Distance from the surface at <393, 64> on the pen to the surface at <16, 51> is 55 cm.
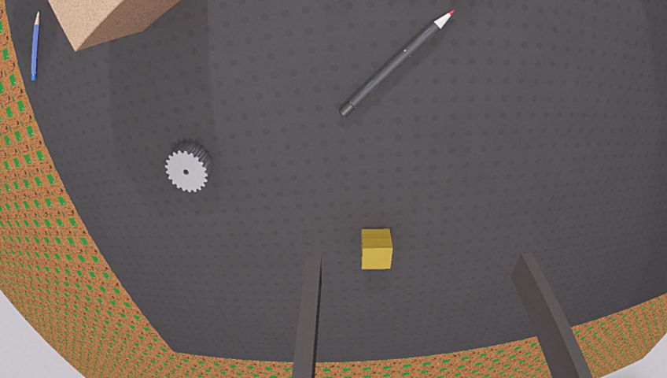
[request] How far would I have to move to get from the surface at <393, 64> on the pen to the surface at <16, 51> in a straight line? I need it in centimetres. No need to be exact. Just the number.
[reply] 55
